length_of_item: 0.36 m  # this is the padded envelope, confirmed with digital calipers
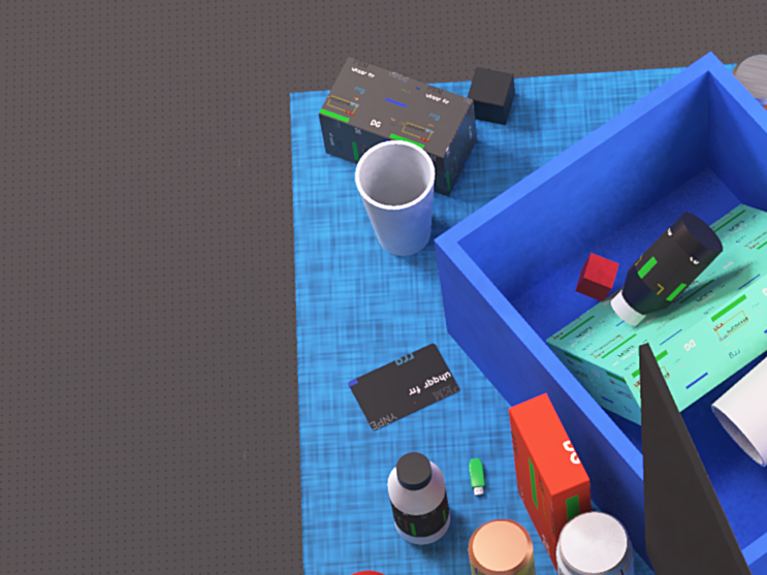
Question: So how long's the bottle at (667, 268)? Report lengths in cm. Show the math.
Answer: Depth ≈ 298.6 cm
Endpoints: (621, 316), (708, 226)
Apparent size = √((708 - 621)² + (316 - 226)²) = 125 px
Focal length ≈ 3520 px
Actual size = depth × apparent size / focal length = 298.6 × 125 / 3520 = 10.6 cm
